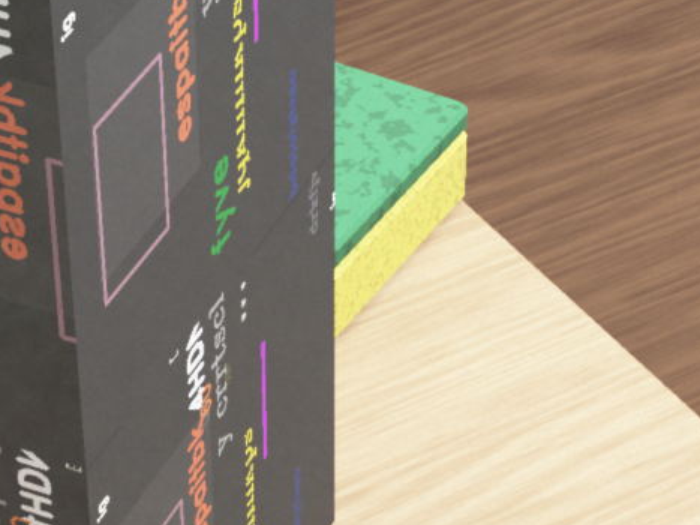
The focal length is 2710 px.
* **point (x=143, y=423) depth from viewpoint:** 0.419 m.
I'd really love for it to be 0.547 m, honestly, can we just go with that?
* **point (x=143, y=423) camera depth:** 0.419 m.
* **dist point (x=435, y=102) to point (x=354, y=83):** 0.019 m.
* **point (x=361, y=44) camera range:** 1.845 m.
